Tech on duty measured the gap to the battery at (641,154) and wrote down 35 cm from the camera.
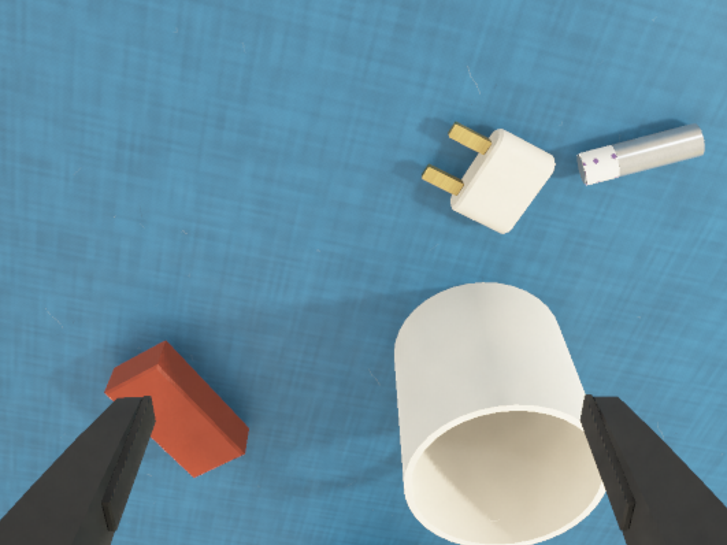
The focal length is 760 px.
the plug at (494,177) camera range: 35.4 cm
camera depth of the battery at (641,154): 35 cm
